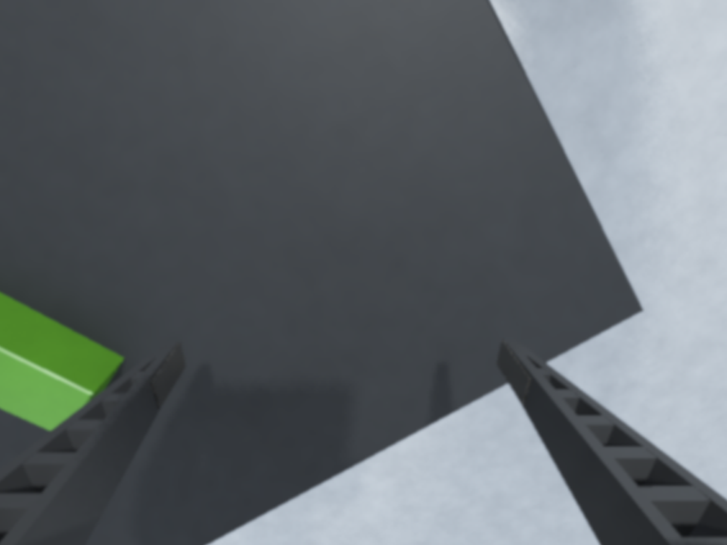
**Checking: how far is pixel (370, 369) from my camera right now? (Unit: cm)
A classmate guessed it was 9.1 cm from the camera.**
20 cm

